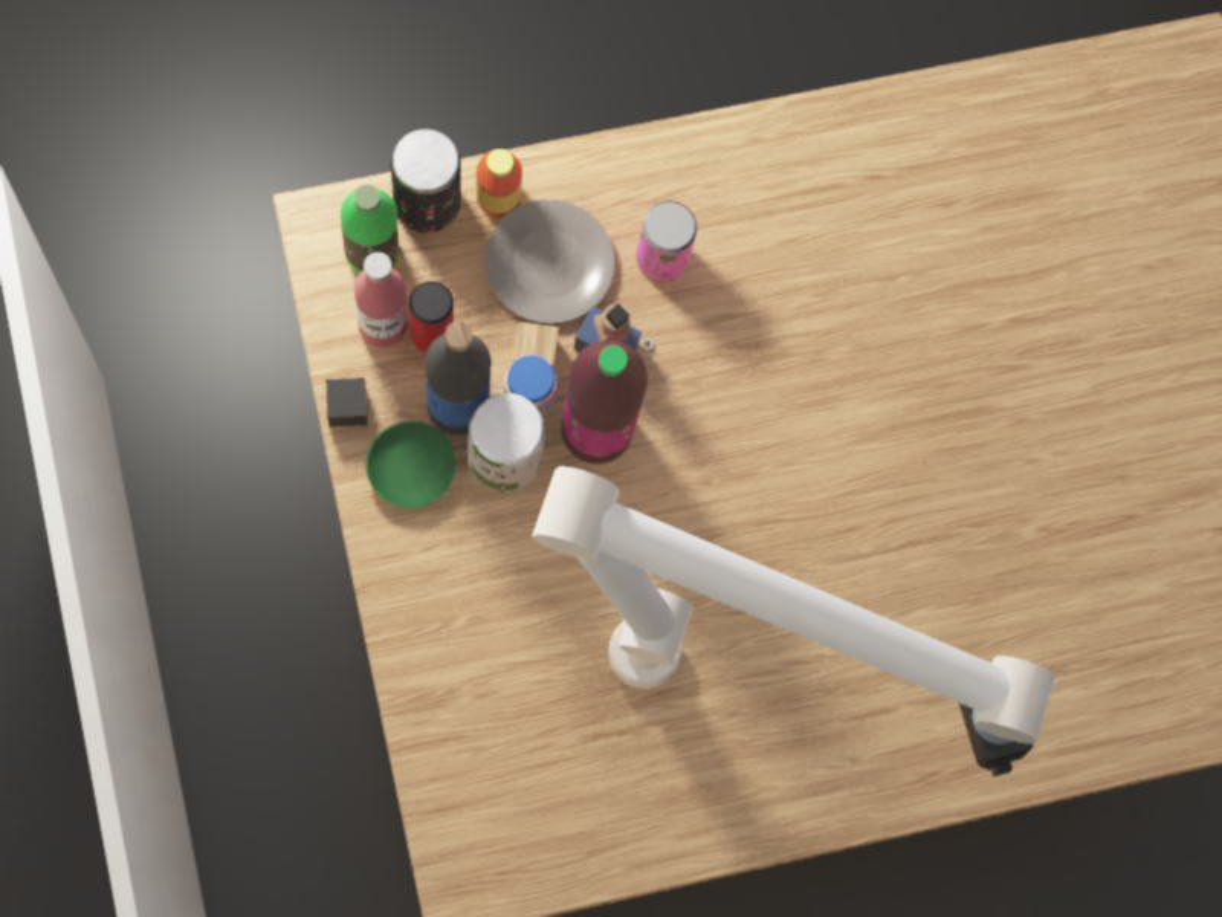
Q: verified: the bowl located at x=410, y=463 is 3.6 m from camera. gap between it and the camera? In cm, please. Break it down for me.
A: Depth = 360.0 cm (as stated)
Answer: 360.0 cm
